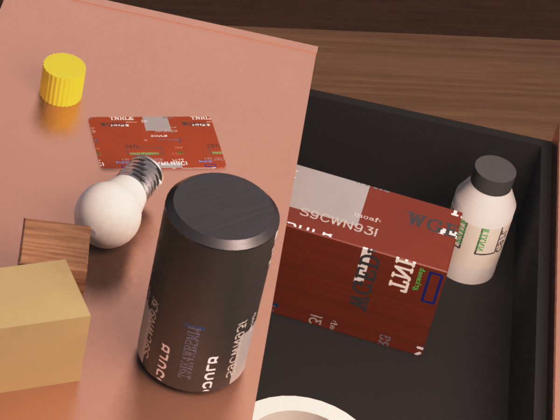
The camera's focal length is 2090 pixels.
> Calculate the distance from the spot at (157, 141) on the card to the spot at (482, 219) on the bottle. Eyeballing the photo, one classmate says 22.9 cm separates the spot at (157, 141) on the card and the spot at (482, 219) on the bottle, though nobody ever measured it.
Somewhere around 24.1 cm.
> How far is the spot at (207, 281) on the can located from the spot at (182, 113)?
Roughly 28.5 cm.
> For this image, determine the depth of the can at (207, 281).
I'd say 117.9 cm.
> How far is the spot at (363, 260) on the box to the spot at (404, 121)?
roughly 16.5 cm
